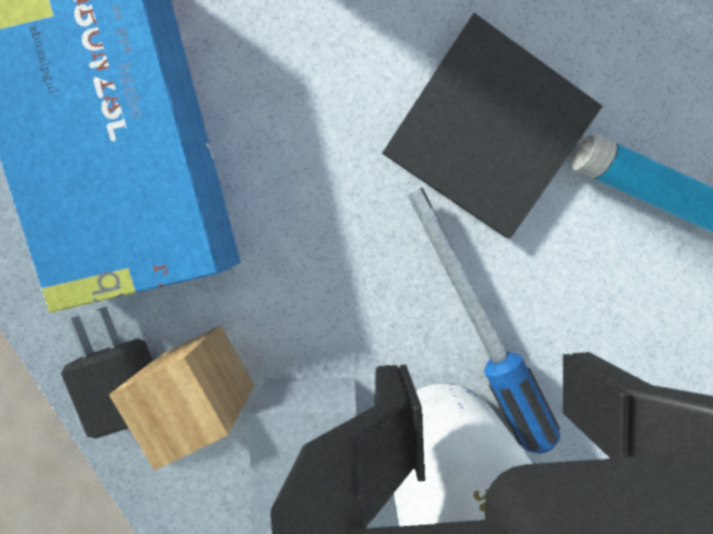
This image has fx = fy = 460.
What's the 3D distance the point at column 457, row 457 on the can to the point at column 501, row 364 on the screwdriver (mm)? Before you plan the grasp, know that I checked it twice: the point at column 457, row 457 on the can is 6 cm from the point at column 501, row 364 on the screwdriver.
60
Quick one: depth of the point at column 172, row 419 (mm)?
162
